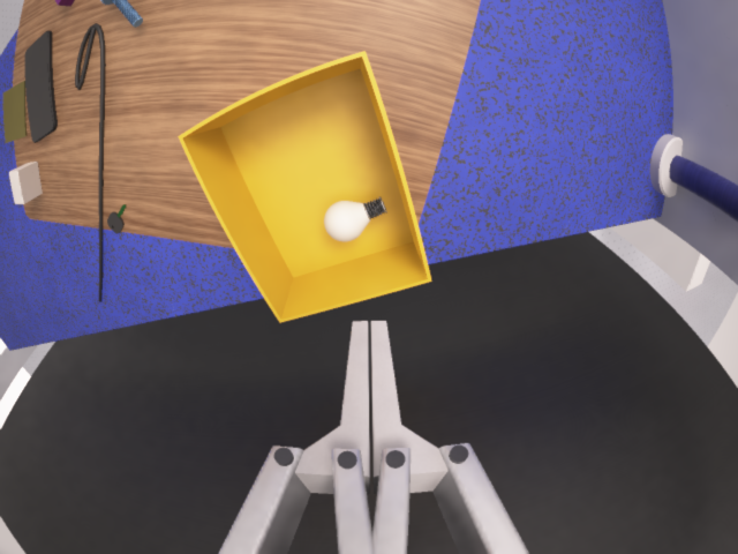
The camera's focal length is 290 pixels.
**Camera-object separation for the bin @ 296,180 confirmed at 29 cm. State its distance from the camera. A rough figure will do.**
29 cm.

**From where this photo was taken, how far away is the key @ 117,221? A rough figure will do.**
29 cm.

